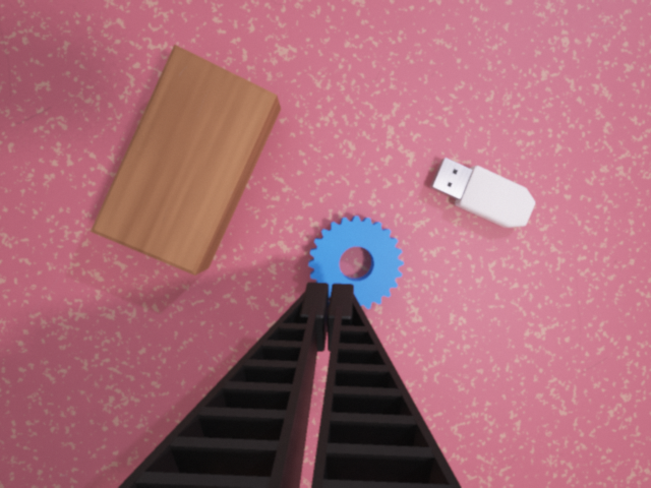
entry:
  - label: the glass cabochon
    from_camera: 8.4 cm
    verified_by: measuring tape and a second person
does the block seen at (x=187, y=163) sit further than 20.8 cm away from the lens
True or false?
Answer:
False.
